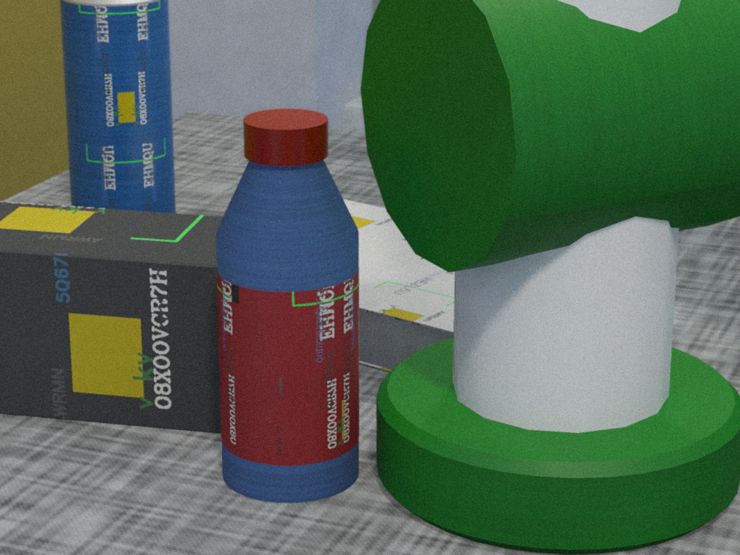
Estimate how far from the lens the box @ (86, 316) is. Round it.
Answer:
28 inches
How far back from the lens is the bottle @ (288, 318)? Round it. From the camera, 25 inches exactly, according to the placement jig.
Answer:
25 inches
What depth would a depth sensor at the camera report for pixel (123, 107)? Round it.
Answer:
35 inches
